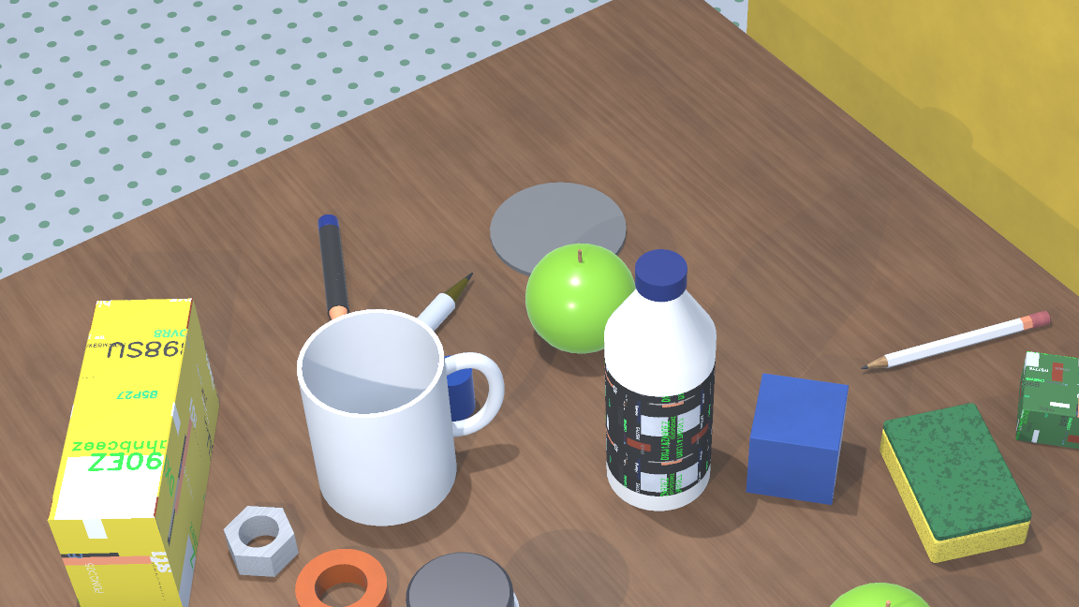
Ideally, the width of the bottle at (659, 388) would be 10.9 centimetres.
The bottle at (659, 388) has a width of 6.5 centimetres.
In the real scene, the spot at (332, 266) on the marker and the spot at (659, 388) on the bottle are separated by 32.3 centimetres, point to point.
